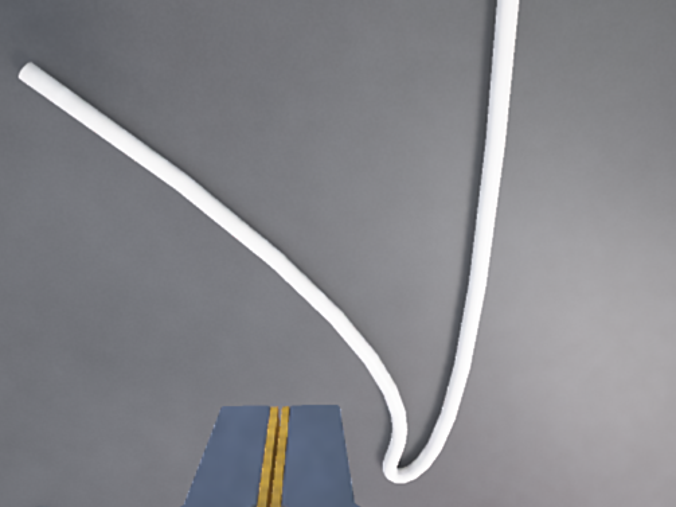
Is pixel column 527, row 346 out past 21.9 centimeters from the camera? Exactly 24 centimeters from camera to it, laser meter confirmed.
Yes.
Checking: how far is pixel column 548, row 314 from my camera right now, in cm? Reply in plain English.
The camera is 23.3 centimeters from pixel column 548, row 314.
